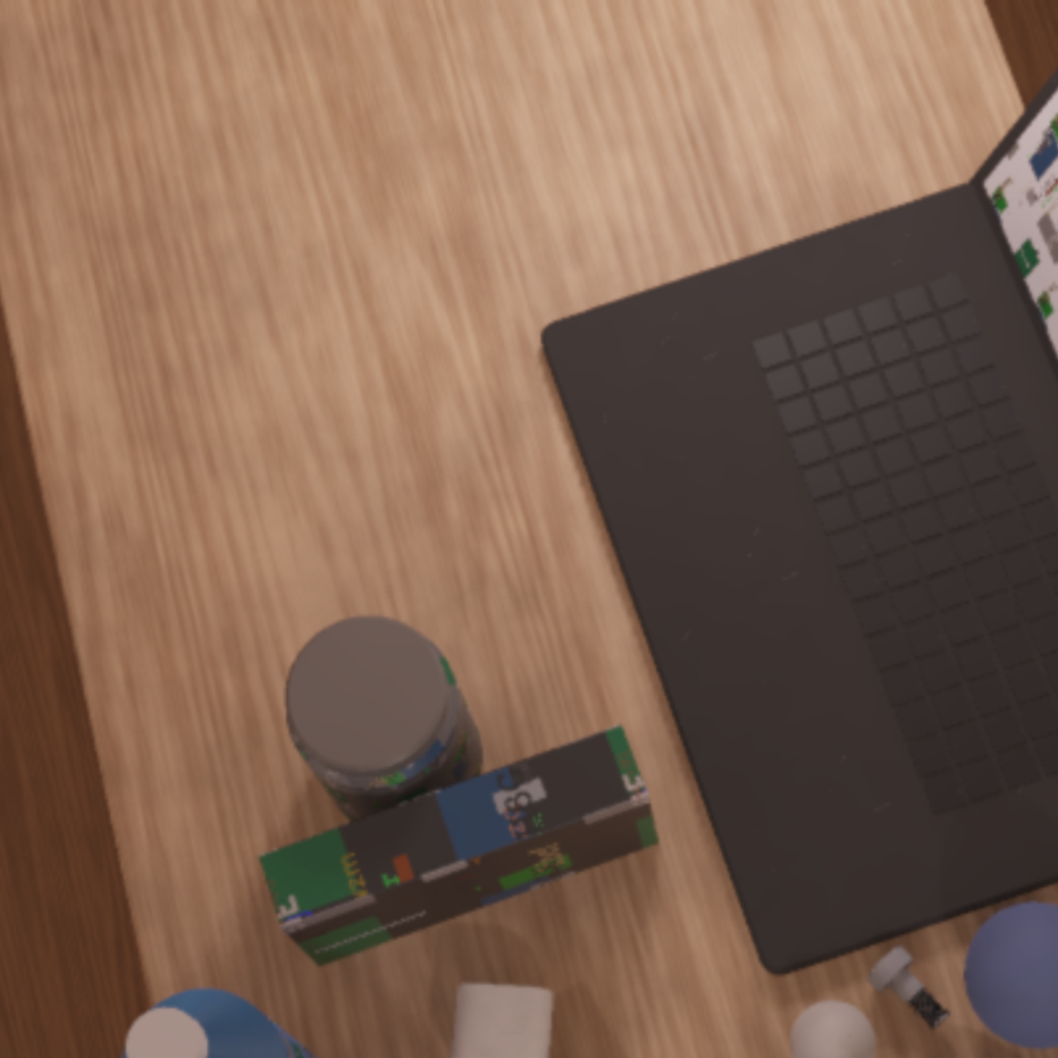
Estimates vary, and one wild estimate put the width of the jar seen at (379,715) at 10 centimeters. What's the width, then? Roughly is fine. Close to 8 centimeters.
